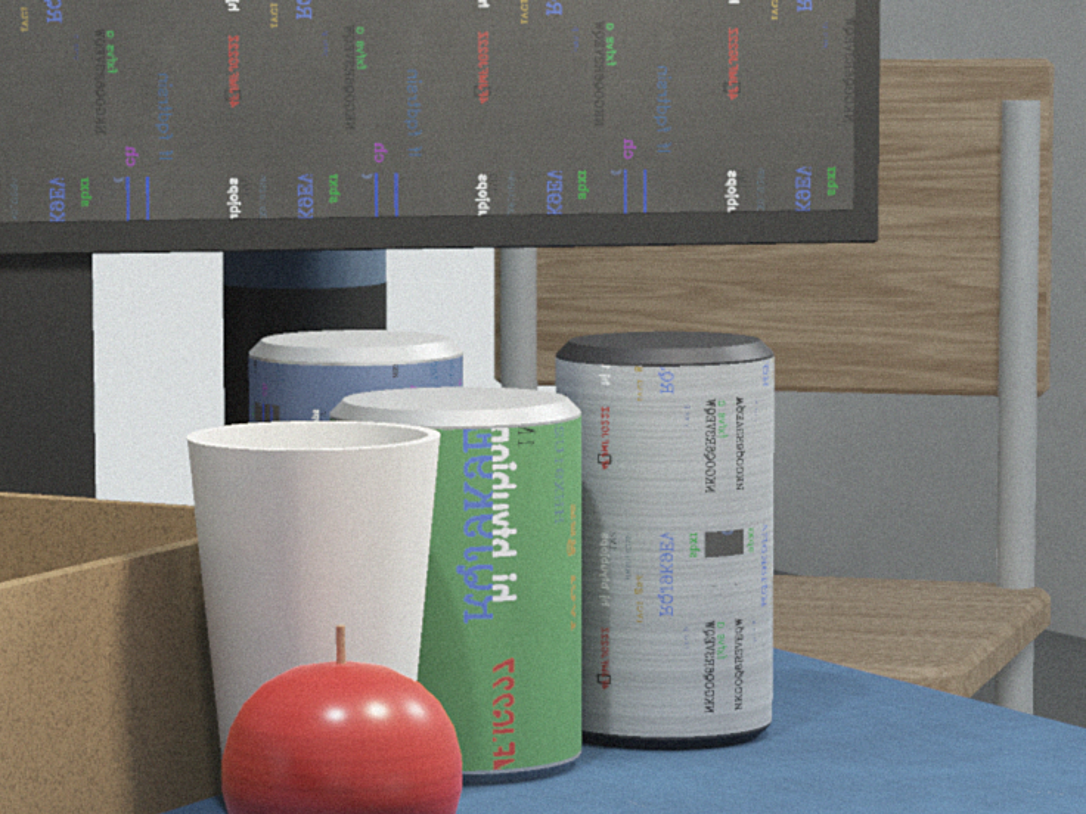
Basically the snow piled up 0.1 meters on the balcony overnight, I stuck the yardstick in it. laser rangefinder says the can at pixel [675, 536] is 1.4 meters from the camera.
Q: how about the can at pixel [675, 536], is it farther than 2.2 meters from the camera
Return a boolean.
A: False
